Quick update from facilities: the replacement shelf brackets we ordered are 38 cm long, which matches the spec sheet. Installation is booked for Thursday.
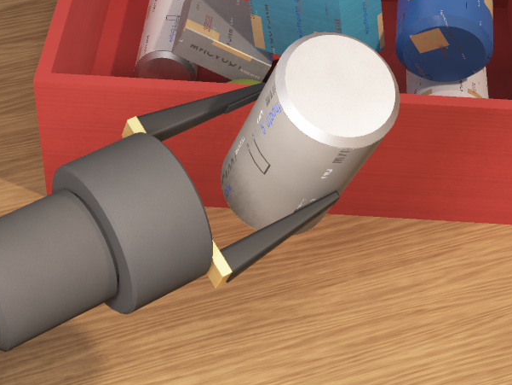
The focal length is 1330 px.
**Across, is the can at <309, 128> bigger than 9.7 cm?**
no

